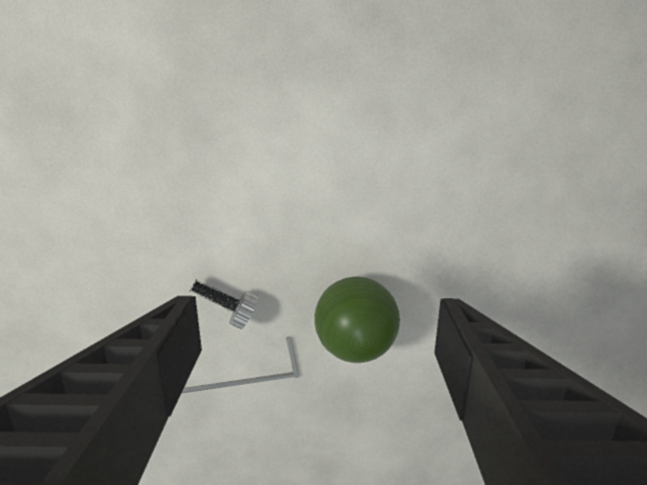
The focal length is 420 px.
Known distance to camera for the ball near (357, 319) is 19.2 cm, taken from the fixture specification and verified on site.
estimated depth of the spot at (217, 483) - 28.2 cm
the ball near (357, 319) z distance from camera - 19.2 cm
